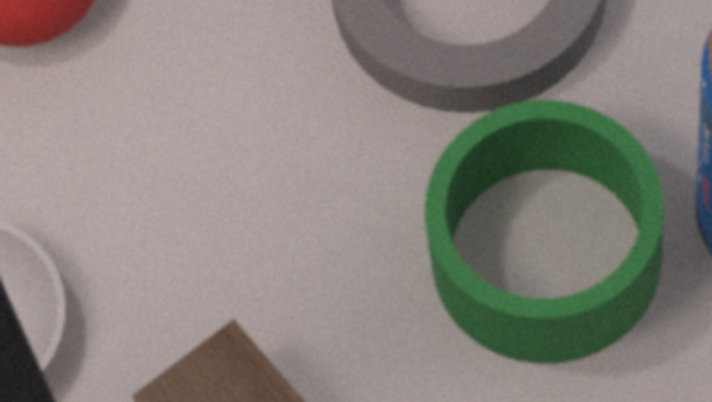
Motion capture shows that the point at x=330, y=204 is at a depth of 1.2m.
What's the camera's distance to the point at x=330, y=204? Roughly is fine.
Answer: 1.2m
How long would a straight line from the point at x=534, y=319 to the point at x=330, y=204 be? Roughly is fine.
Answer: 0.1m
